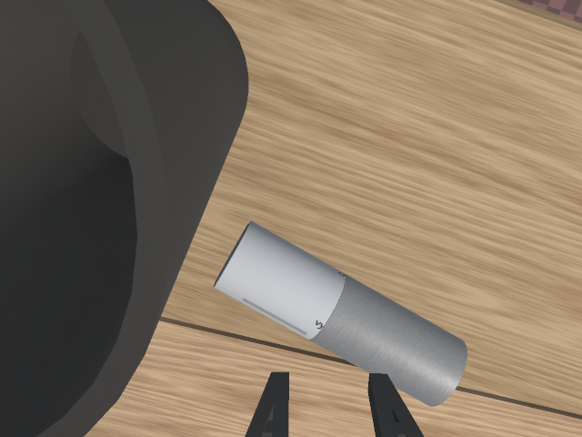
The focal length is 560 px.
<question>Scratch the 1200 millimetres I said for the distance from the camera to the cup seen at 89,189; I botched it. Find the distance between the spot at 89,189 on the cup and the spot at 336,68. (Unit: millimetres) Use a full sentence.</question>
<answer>The segment joining the spot at 89,189 on the cup and the spot at 336,68 has a length of 69 millimetres.</answer>
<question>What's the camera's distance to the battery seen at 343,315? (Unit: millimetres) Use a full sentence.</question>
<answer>The camera is separated from the battery seen at 343,315 by 147 millimetres.</answer>
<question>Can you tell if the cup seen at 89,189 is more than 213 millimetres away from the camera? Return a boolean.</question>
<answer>false</answer>
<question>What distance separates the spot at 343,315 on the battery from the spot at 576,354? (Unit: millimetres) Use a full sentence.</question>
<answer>Measured in 3D, the distance from the spot at 343,315 on the battery to the spot at 576,354 is 75 millimetres.</answer>
